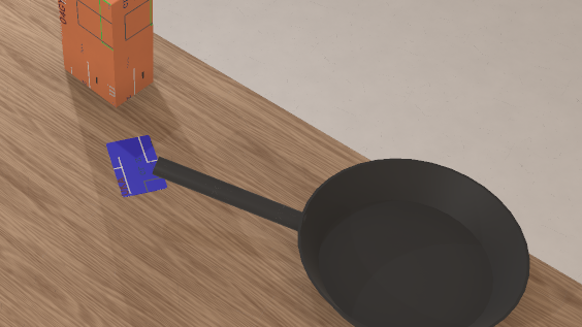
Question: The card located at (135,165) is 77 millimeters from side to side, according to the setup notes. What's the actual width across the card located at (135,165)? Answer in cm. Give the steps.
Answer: Real span = 7.7 cm (from the question)
Answer: 7.7 cm
